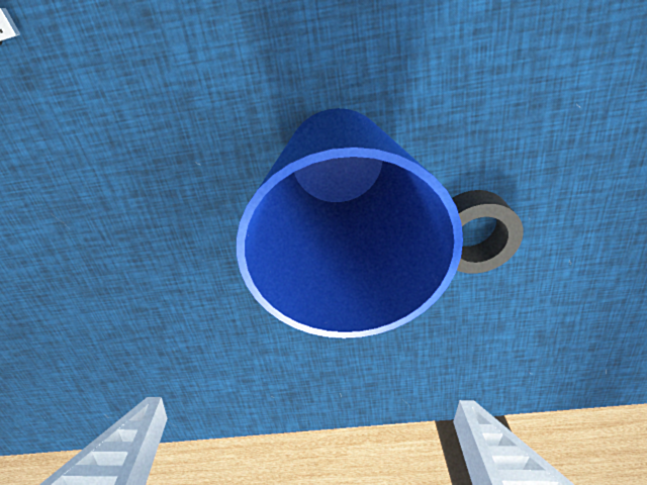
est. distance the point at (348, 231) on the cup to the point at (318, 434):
61.6 inches
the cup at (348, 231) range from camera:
8.9 inches
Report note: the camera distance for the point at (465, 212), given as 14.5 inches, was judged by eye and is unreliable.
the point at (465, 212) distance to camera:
9.3 inches
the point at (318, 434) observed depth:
62.8 inches
